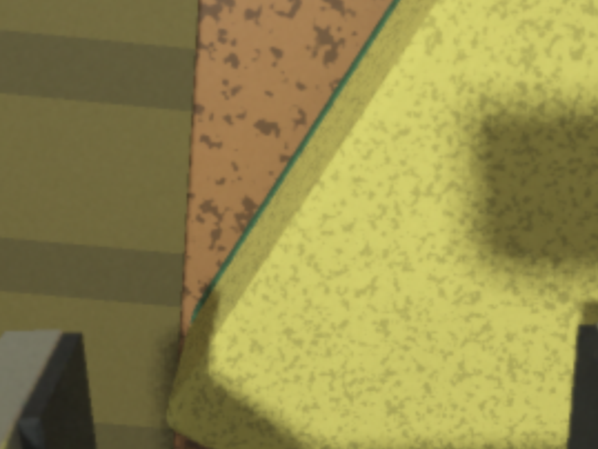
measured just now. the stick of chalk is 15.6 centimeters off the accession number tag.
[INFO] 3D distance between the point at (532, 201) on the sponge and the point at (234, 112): 5.6 centimeters.
